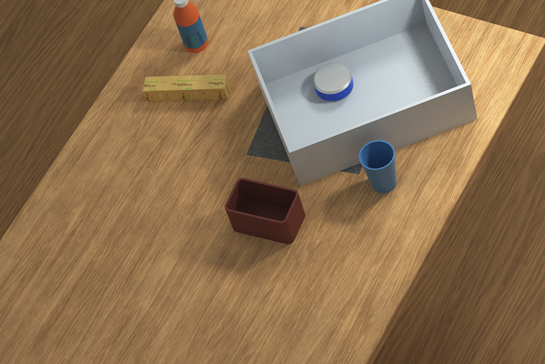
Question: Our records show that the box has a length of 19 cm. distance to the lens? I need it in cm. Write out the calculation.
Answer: Physical size = 19.0 cm (as stated)
Endpoints: (143, 89), (229, 86)
Size in the image = √((229 - 143)² + (89 - 86)²) = 86 px
Focal length ≈ 1910 px
Distance = focal length × physical size / size in the image = 1910 × 19.0 / 86 = 422.0 cm
